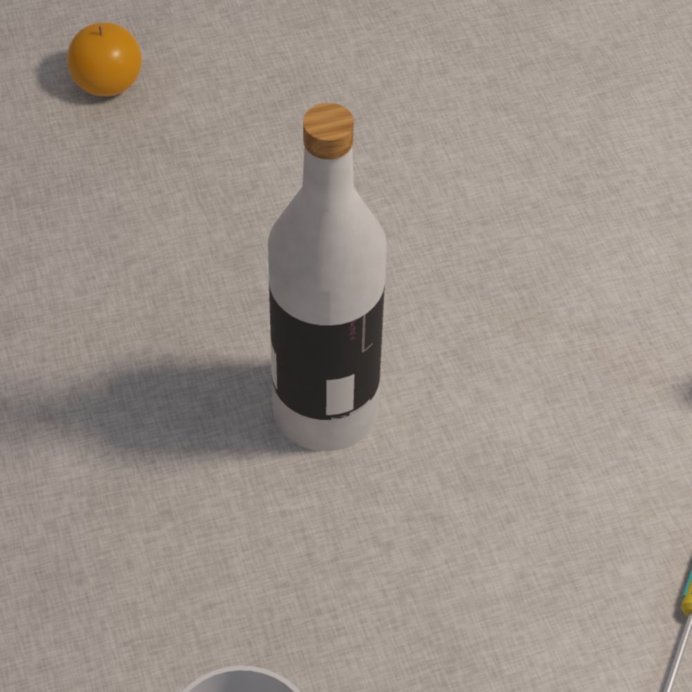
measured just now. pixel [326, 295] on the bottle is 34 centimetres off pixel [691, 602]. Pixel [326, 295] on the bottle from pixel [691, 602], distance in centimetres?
34 centimetres

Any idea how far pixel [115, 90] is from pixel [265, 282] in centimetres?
23.1 centimetres

